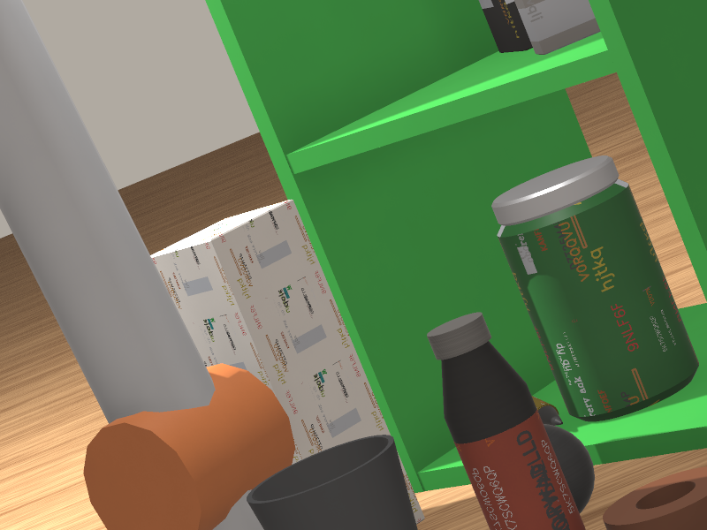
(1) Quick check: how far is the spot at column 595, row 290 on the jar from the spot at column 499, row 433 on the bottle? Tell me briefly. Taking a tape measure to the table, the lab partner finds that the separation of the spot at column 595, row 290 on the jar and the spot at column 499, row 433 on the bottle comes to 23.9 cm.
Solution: It comes to 23.9 cm.
